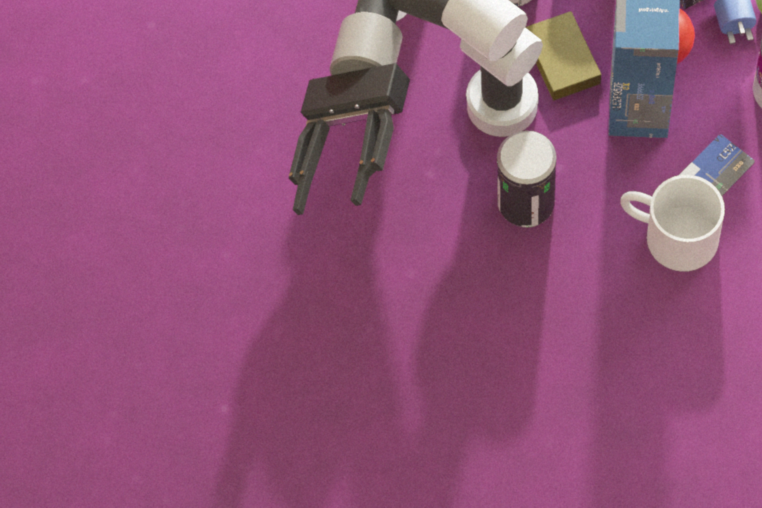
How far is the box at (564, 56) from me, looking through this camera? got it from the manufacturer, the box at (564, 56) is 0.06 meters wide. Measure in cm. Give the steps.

True size ≈ 6.0 cm, as given
Edges: (538, 66), (586, 44)
Apparent size = √((586 − 538)² + (66 − 44)²) = 53 px
Focal length ≈ 2360 px
Distance = focal length × true size / apparent size = 2360 × 6.0 / 53 = 267.2 cm
